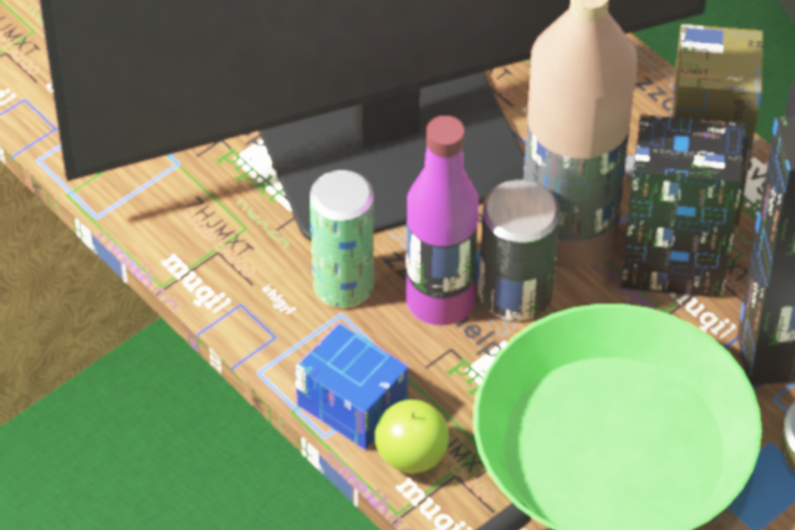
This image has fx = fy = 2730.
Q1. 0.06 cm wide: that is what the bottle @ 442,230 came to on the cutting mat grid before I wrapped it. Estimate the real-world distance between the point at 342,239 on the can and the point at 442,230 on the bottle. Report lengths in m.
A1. Estimated: 0.09 m.

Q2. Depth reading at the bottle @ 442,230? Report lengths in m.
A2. Close to 2.28 m.

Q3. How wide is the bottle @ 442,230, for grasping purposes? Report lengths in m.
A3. 0.06 cm can't be right. It looks like about 0.06 m.

